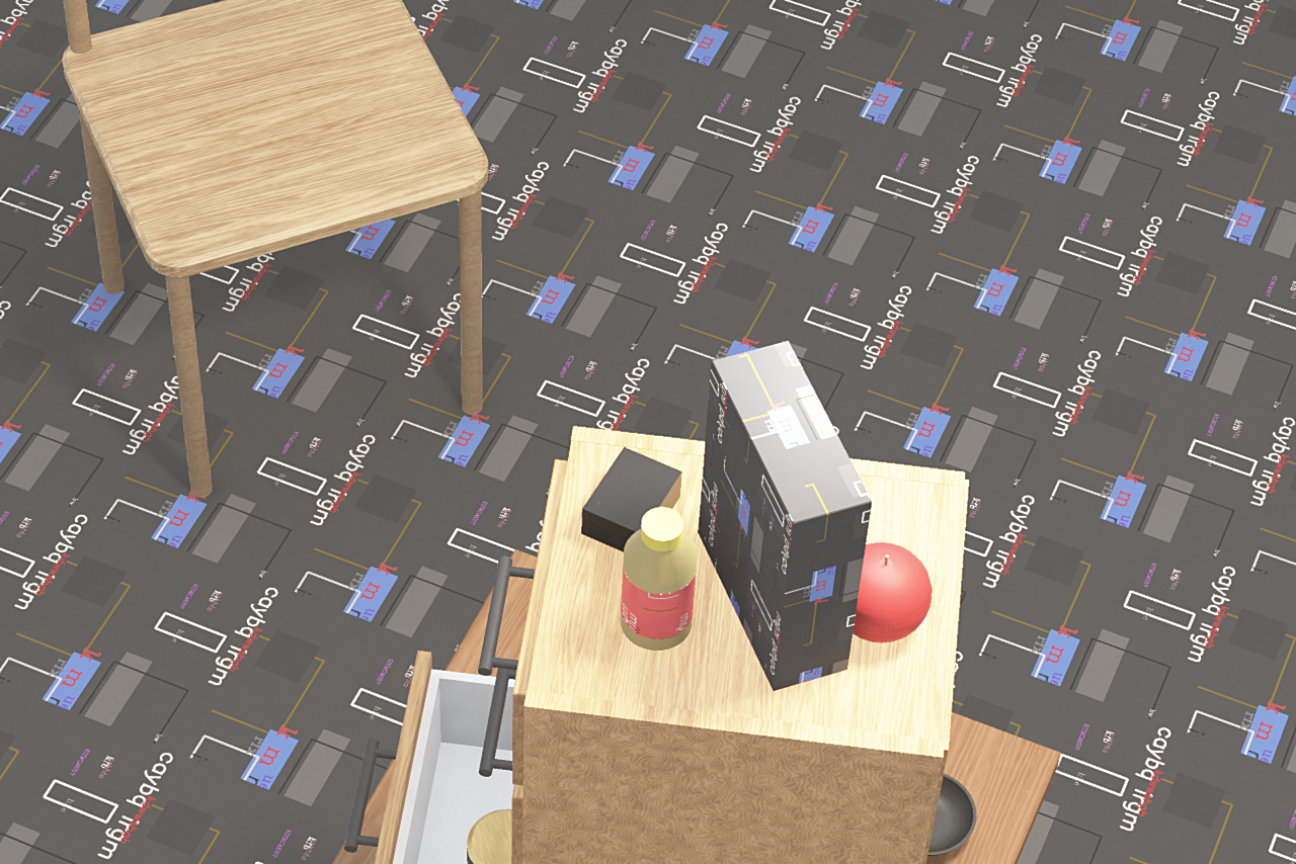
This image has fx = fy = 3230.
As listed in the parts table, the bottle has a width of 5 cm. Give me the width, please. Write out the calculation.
Real size = 5.0 cm (given)
So the width is 5.0 cm.
